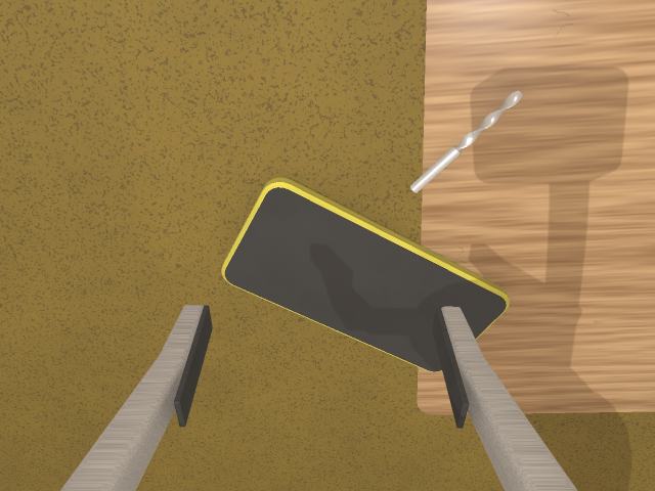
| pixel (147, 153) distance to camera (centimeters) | 23.2 |
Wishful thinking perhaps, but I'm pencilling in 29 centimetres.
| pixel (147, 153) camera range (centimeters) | 23.2 |
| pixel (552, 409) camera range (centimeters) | 31.9 |
